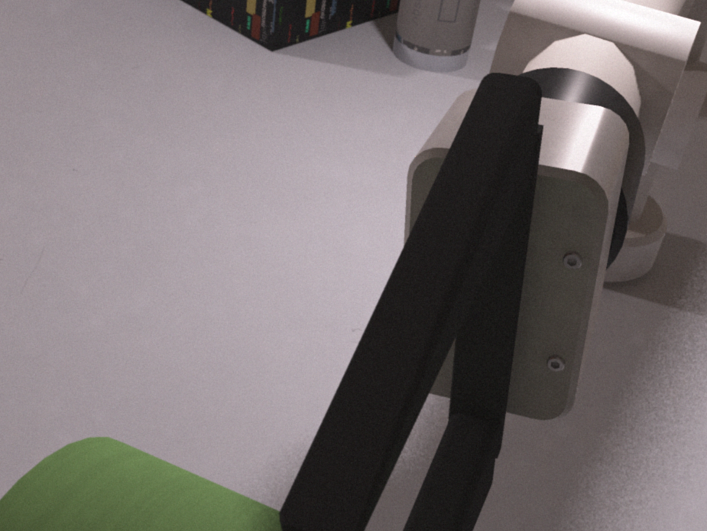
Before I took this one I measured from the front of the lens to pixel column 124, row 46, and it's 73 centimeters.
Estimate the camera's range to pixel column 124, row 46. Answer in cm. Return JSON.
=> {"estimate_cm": 73}
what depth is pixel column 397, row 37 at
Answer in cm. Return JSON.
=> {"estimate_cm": 76.9}
